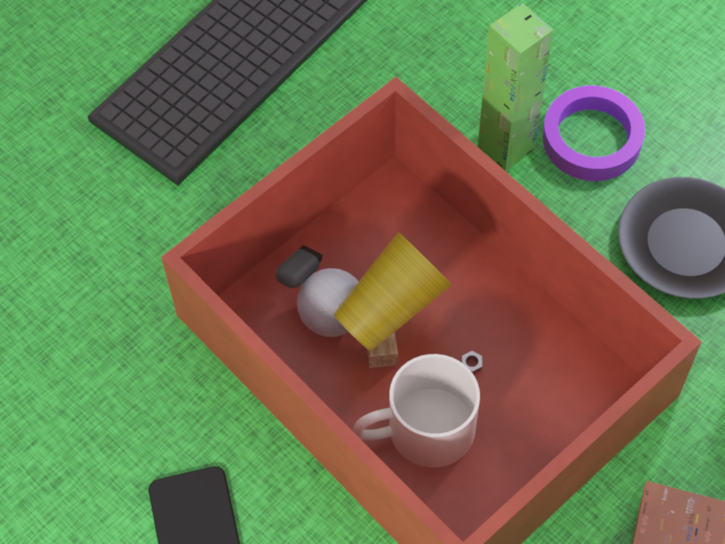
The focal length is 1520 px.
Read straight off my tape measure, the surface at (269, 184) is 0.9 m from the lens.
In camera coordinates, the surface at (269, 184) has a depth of 0.9 m.
